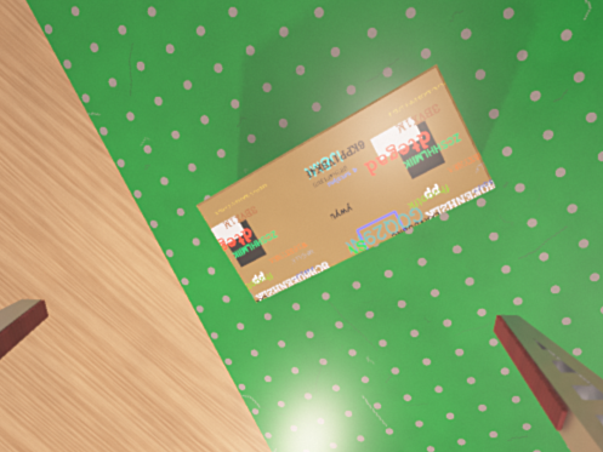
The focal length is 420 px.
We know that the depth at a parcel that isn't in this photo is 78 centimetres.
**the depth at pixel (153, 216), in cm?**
22.4 cm

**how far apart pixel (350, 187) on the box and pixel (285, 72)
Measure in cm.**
7.1 cm

